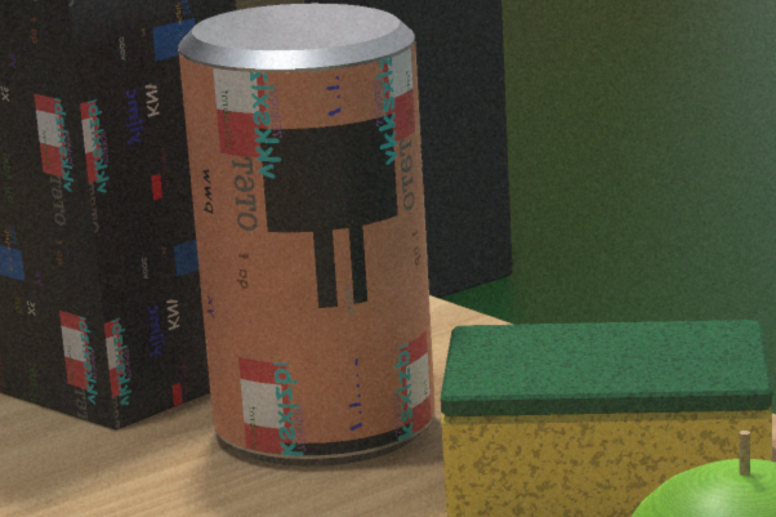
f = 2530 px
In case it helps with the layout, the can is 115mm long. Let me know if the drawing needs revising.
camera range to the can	610mm
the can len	115mm
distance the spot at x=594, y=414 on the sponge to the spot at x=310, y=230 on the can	84mm
